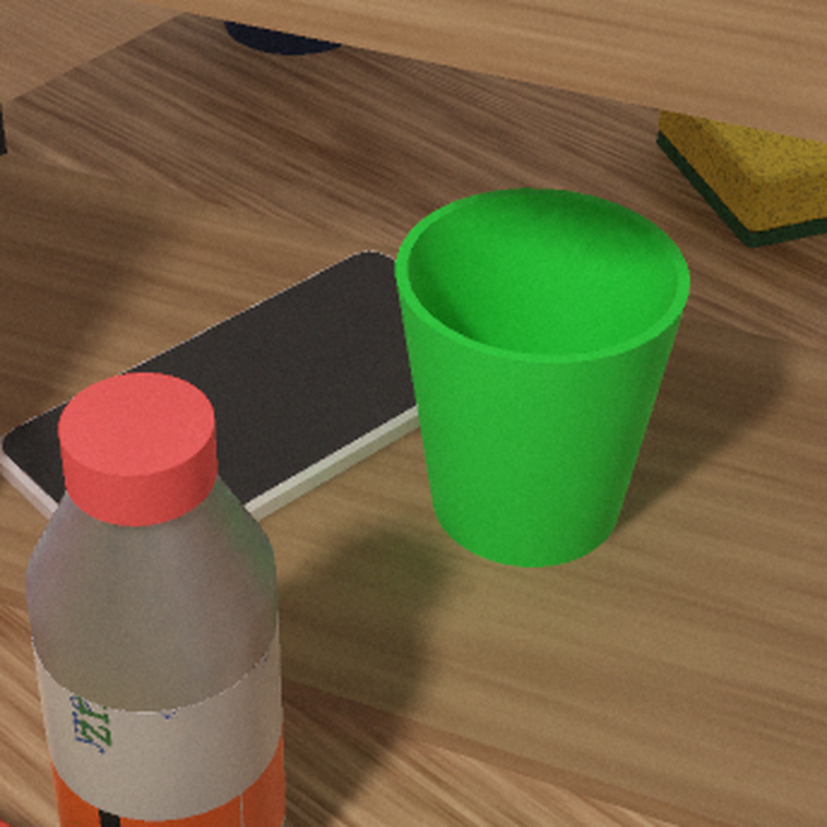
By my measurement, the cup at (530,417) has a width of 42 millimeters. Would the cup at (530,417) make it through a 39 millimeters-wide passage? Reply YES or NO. NO
